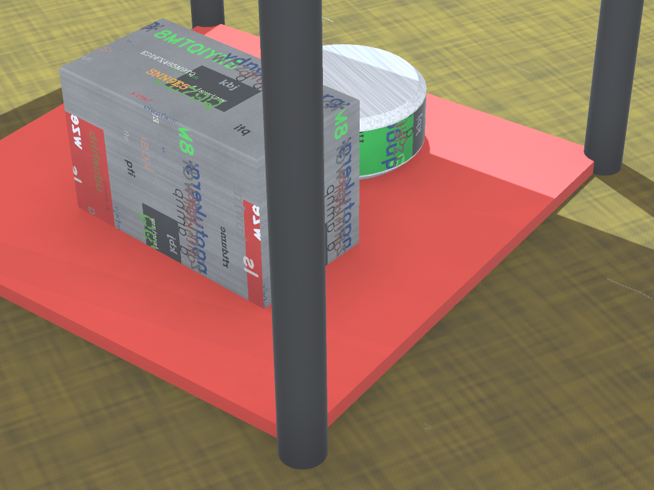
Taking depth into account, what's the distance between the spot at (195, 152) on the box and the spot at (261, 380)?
3.9 inches.
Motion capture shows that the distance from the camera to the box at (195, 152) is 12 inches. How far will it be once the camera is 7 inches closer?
5 inches.
